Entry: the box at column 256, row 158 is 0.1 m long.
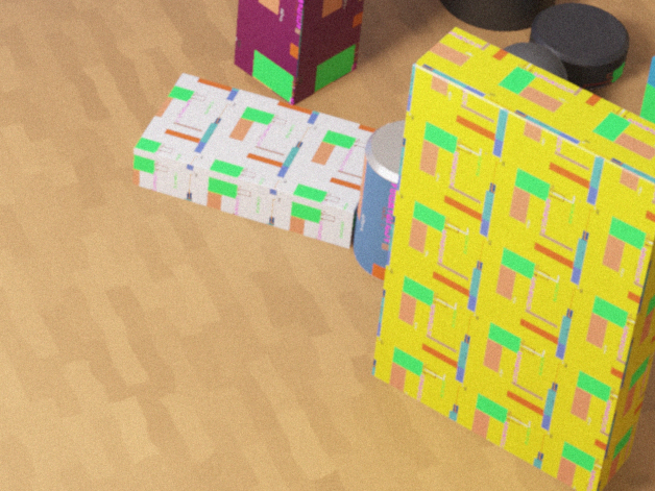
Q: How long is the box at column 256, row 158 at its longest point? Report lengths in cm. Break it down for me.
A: Physical size ≈ 10.0 cm, as given
So the length is 10.0 cm.
